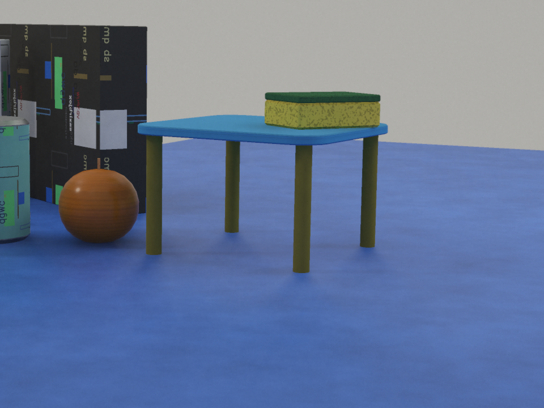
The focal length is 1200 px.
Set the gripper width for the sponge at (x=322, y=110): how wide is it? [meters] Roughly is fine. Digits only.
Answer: 0.03
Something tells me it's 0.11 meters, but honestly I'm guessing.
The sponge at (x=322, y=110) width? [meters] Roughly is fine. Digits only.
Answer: 0.03
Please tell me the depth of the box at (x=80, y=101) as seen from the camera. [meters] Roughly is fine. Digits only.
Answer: 1.25
